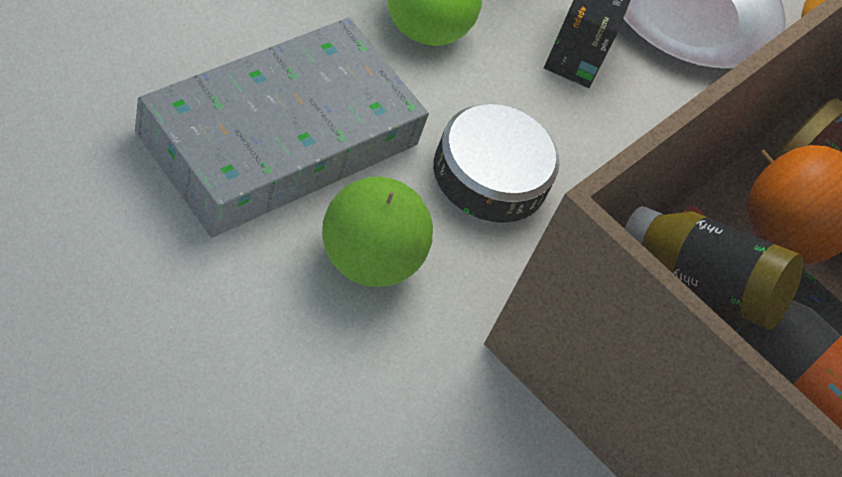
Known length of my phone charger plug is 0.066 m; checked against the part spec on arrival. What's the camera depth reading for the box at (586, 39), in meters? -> 1.002 m
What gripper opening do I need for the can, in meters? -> 0.083 m
